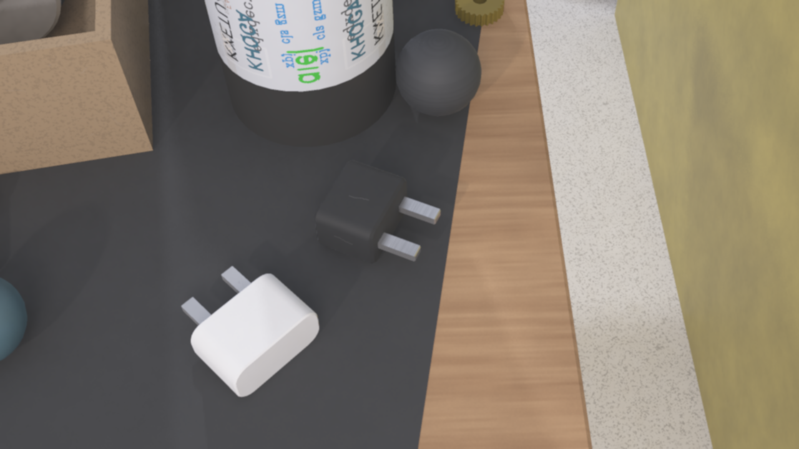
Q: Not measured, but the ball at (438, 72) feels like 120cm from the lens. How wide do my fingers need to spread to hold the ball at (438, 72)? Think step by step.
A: Distance from the camera: about 45.2 cm
Edge pixels: (407, 103), (469, 41)
Apparent size = sqrt((469 - 407)^2 + (103 - 41)^2) = 88 px
Focal length: about 930 px
Actual size = distance from the camera * apparent size / focal length = 45.2 * 88 / 930 = 4.3 cm
